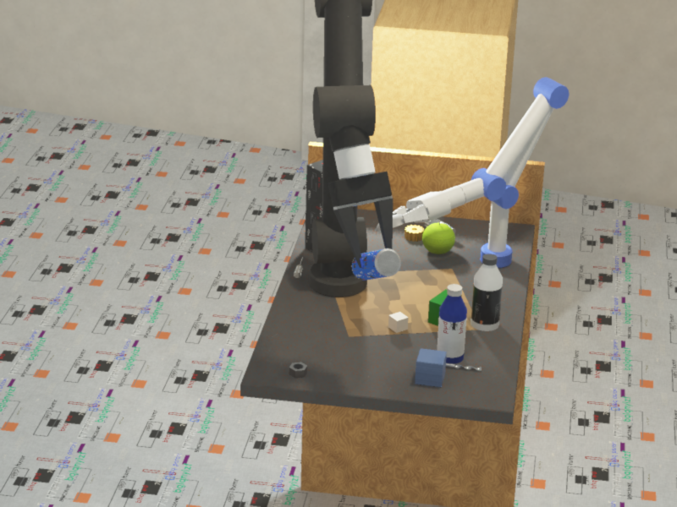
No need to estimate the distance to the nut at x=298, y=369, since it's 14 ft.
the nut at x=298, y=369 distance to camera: 14 ft
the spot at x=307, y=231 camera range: 16 ft
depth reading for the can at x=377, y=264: 13 ft
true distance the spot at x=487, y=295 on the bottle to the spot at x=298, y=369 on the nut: 2 ft
